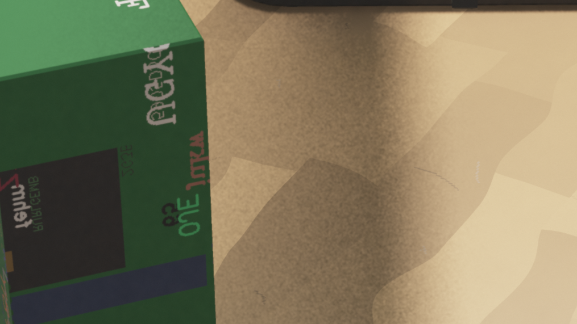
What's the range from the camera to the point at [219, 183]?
85.8 cm
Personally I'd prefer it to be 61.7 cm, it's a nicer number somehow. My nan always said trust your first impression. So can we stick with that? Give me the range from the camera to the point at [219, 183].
85.8 cm
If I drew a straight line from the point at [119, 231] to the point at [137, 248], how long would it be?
0.9 cm
